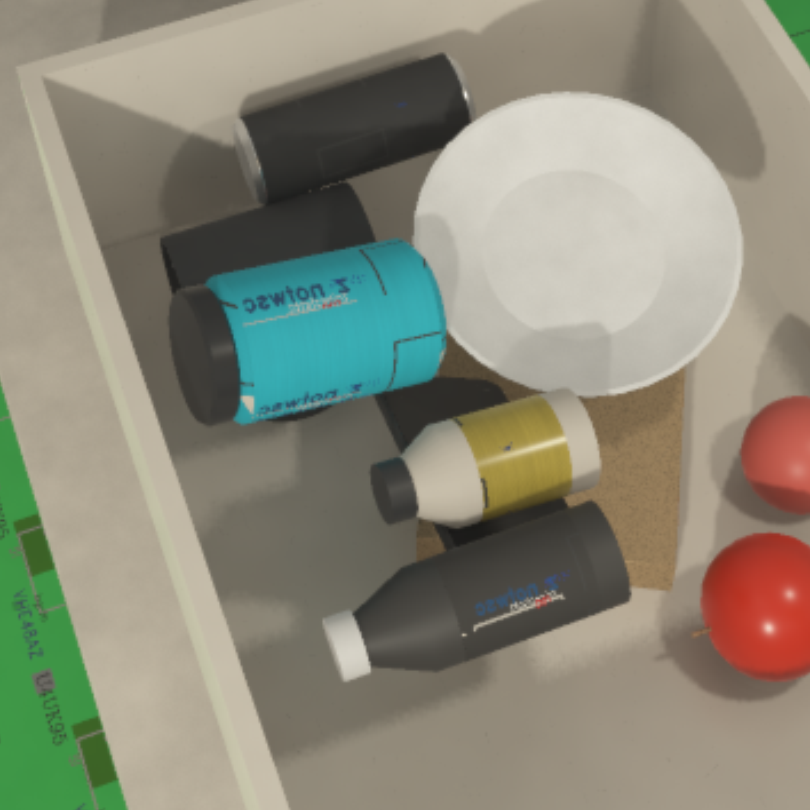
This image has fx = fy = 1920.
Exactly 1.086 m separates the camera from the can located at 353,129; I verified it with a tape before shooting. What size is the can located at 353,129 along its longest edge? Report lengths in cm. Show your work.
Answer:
Depth ≈ 108.6 cm (your figure)
Edge pixels: (241, 165), (469, 91)
Size in the image = sqrt((469 - 241)^2 + (165 - 91)^2) = 240 px
Actual size = depth * size in the image / focal length = 108.6 * 240 / 1920 = 13.6 cm
